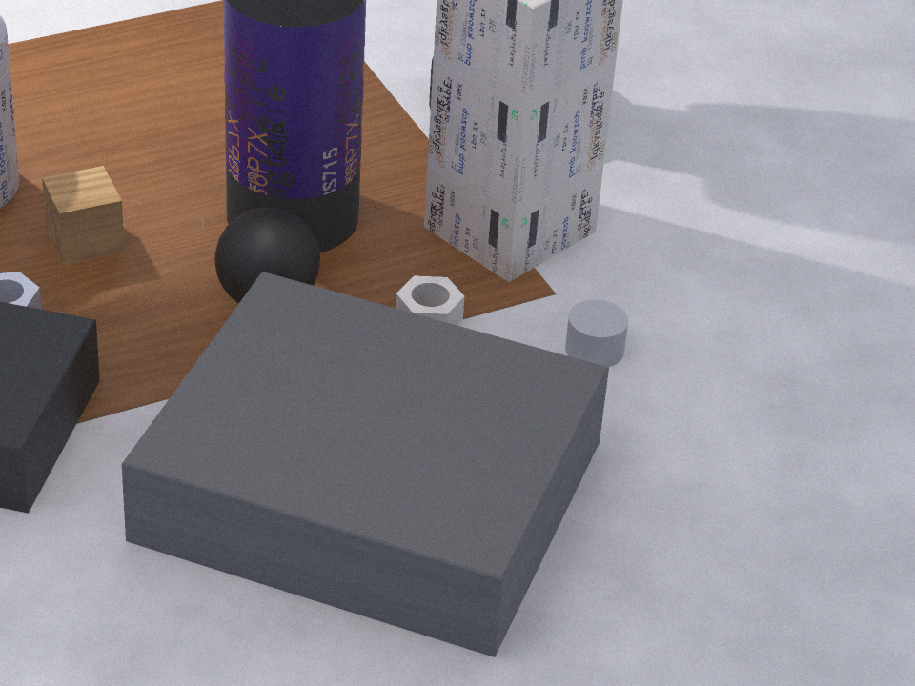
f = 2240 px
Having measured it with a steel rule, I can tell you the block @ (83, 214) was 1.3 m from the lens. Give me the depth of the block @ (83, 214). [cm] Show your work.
Depth = 130.0 cm (given)
Answer: 130.0 cm
